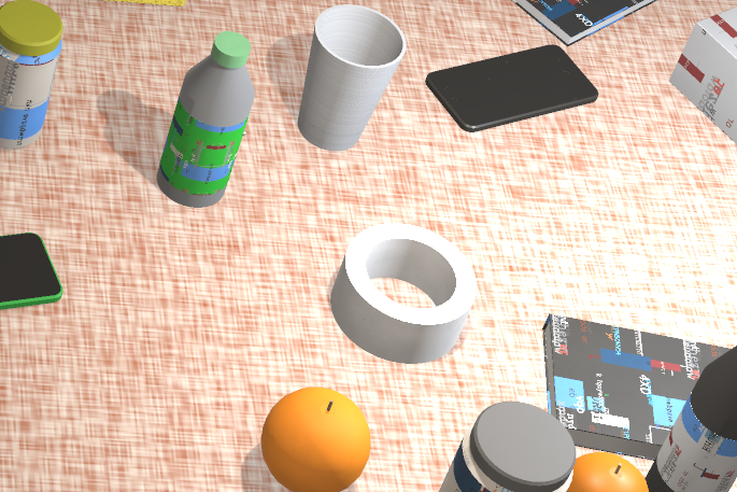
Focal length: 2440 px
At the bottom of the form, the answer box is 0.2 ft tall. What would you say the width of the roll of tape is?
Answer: Around 0.4 ft
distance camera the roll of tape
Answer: Around 6.3 ft
